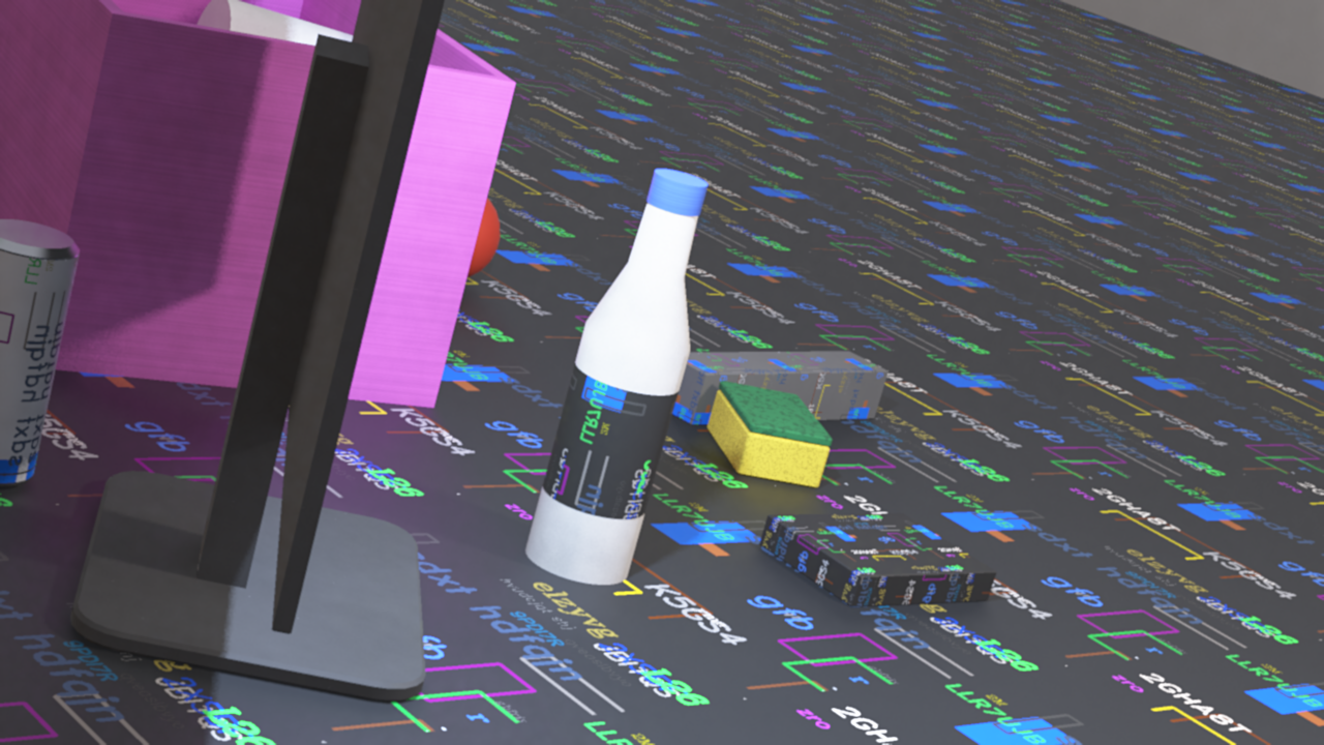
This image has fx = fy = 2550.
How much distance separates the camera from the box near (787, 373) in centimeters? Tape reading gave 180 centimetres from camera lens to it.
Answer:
180 centimetres
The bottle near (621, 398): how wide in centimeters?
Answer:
5.9 centimetres
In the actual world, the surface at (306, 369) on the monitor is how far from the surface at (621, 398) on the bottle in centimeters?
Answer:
25.7 centimetres
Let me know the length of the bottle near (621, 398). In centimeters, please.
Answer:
23.3 centimetres
